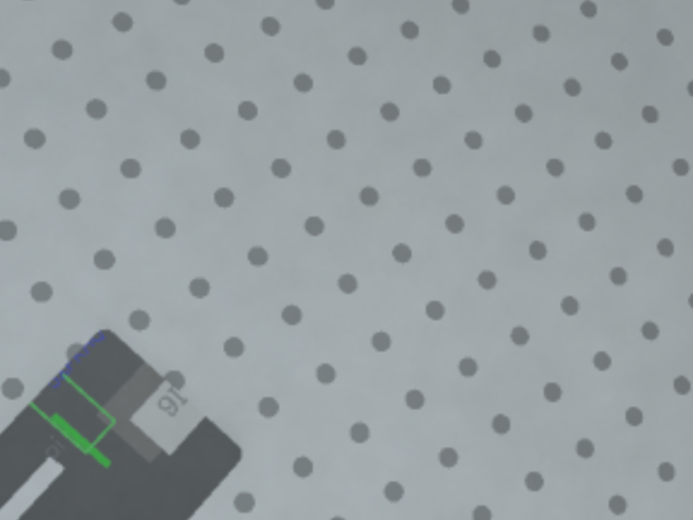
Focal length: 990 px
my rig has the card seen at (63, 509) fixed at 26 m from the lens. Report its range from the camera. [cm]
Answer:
About 26 centimetres, going by the photo. Is 26 m a typo?
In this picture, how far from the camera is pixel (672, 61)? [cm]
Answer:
35 centimetres
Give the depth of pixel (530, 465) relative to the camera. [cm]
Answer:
30 centimetres
